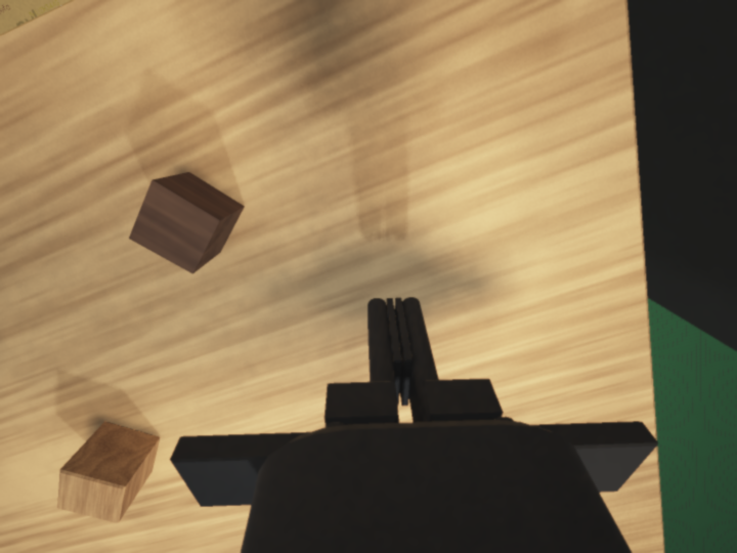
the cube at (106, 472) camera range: 16.2 cm
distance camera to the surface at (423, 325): 10.7 cm
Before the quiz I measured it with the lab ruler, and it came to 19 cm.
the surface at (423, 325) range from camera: 19 cm
